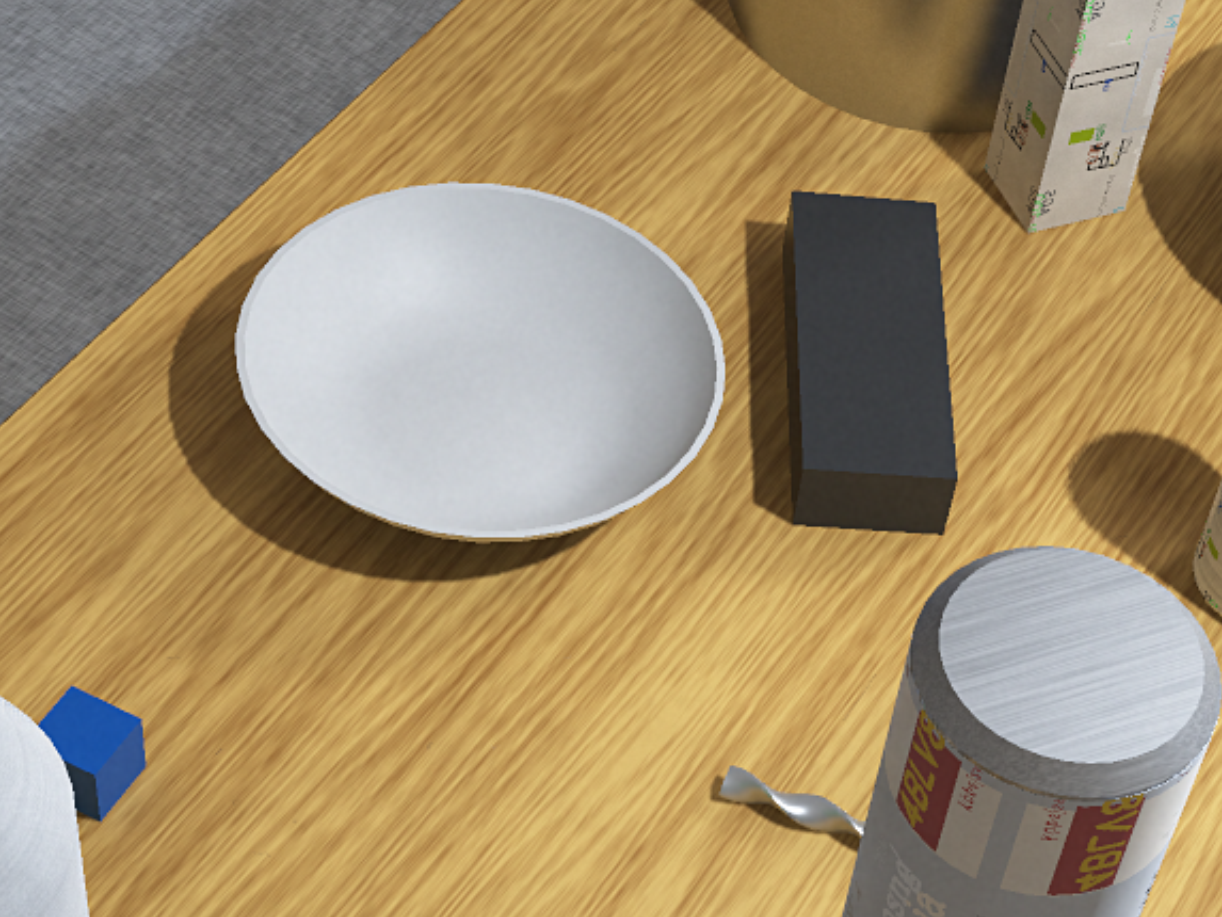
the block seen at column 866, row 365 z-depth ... 1080mm
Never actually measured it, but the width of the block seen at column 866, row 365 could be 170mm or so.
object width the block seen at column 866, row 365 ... 60mm
